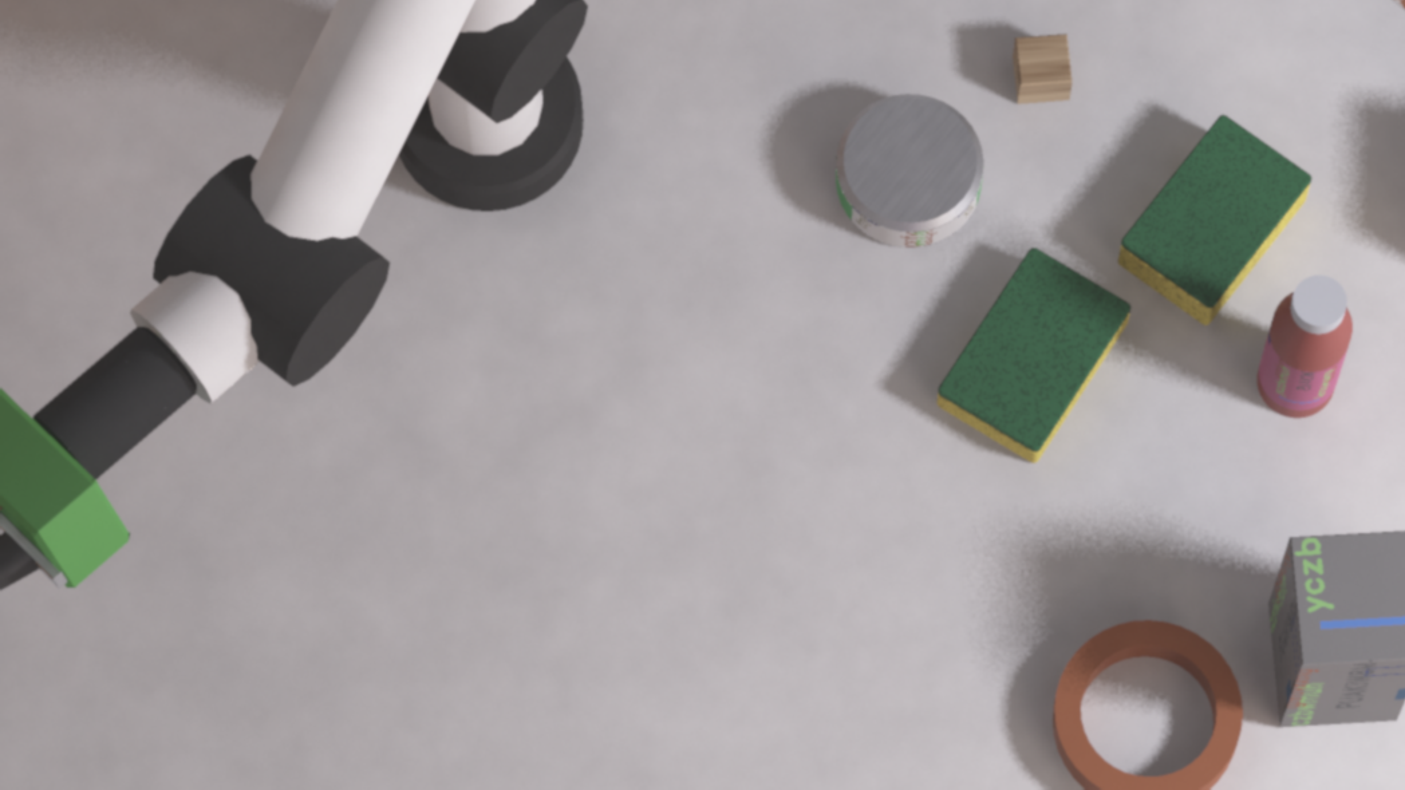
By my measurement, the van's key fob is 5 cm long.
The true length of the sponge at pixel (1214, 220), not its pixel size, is 11 cm.
